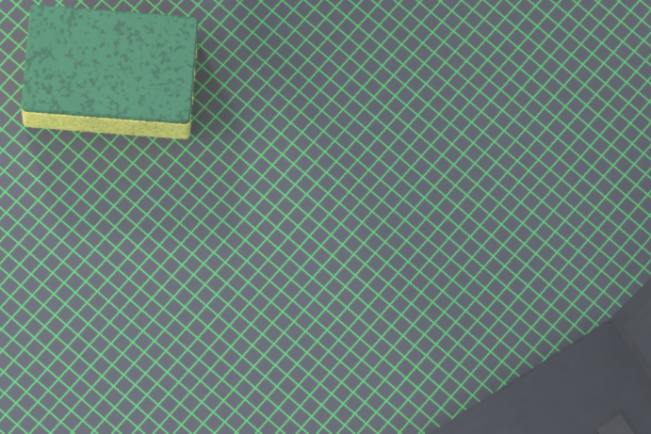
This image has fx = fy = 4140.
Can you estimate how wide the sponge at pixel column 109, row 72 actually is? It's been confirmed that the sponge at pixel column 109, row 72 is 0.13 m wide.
0.13 m
